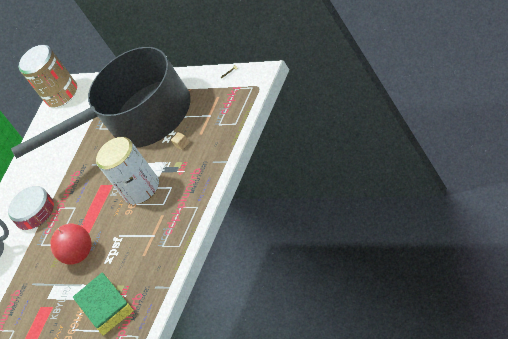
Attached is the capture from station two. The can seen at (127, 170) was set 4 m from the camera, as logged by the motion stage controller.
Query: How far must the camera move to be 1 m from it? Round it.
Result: 3 m
